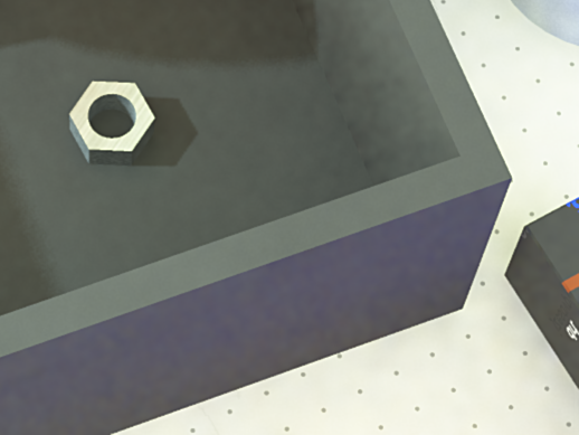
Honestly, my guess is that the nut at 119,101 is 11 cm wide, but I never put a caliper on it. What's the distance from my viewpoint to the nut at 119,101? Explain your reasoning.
Actual size ≈ 2.9 cm
Endpoints: (69, 123), (153, 123)
Size in the image = 153 − 69 = 84 px
Focal length ≈ 2690 px
Depth = focal length × actual size / size in the image = 2690 × 2.9 / 84 = 92.9 cm
